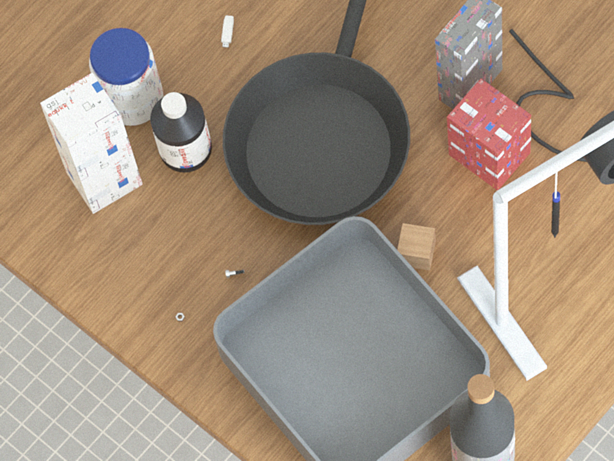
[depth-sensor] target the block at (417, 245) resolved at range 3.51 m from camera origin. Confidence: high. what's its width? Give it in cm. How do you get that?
Depth = 351.0 cm (from the question)
Edges: (398, 243), (434, 249)
Apparent size = sqrt((434 - 398)^2 + (249 - 243)^2) = 36 px
Focal length: about 2800 px
Real size = depth * apparent size / focal length = 351.0 * 36 / 2800 = 4.5 cm
